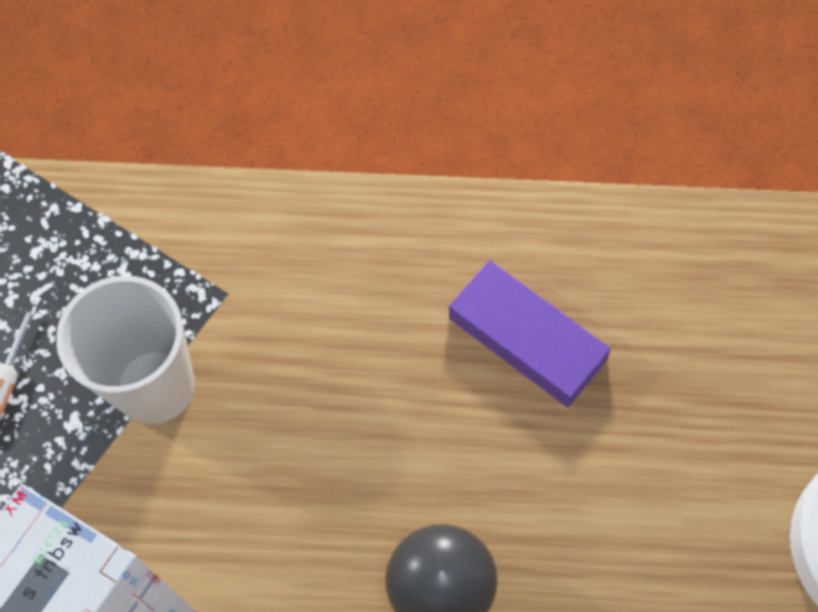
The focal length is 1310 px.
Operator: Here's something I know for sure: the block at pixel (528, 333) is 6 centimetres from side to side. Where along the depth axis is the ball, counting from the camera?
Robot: It's 97.1 centimetres away.
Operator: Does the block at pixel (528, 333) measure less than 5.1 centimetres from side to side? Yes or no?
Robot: no
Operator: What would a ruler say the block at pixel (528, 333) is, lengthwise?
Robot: It's 13.3 centimetres long.
